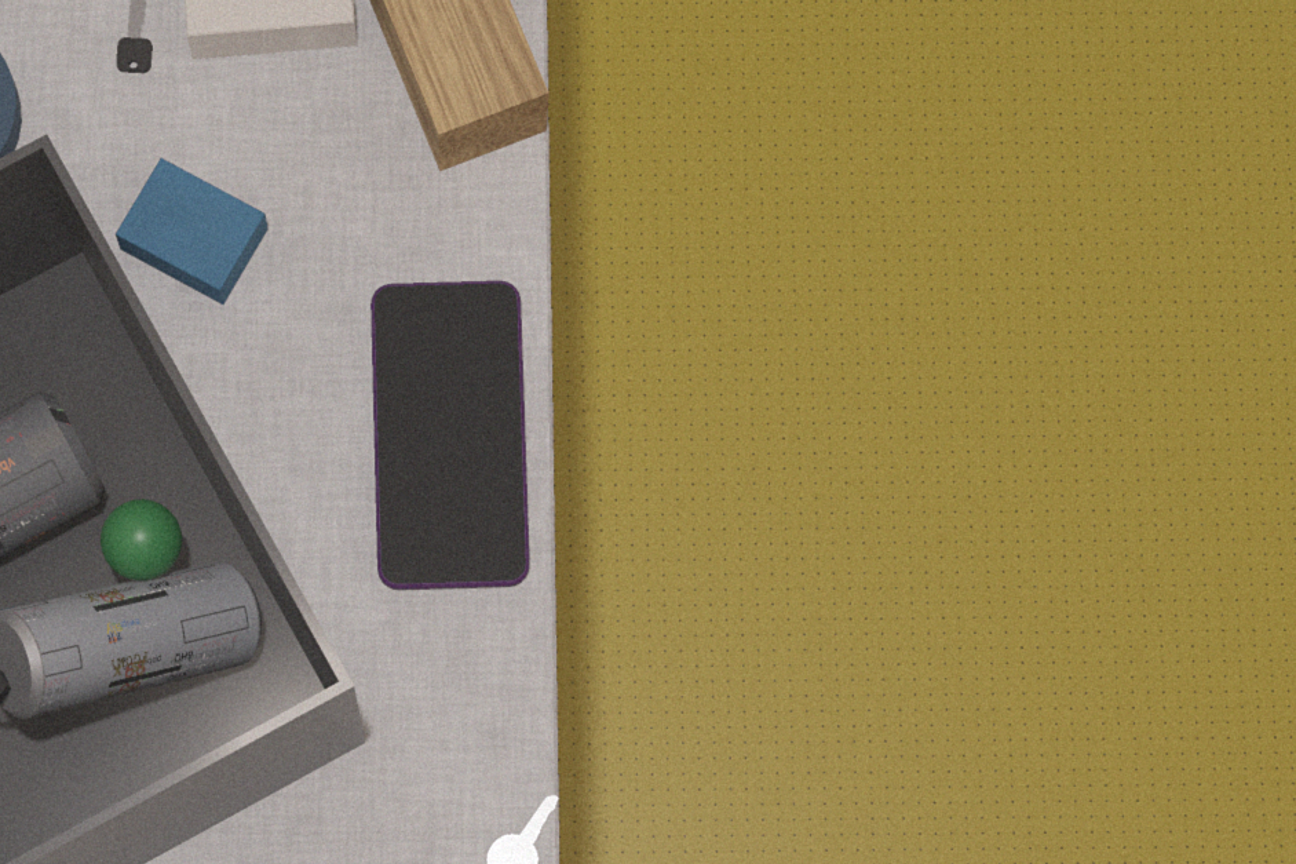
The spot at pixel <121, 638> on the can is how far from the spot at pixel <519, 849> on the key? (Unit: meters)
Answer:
0.23 m.
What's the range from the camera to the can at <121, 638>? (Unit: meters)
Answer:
1.64 m.
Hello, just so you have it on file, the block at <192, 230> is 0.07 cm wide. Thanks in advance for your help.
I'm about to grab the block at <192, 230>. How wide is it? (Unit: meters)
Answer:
About 0.07 m, going by the photo. Is 0.07 cm a typo?
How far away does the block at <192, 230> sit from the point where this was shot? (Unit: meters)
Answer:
1.74 m.
